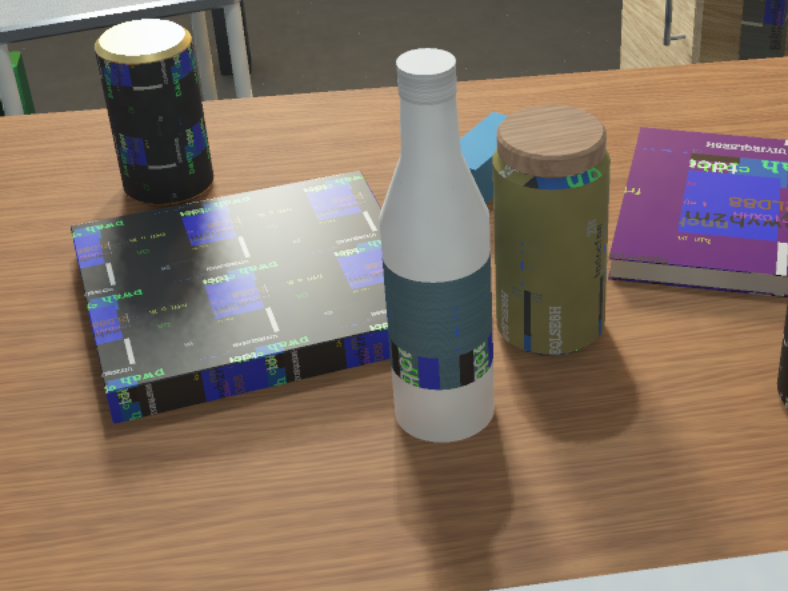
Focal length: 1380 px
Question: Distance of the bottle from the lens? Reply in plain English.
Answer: I'd estimate 73.7 cm.

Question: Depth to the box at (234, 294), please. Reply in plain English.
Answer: Maybe 88.6 cm.

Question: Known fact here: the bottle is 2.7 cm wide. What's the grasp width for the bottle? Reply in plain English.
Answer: 2.7 cm wide.

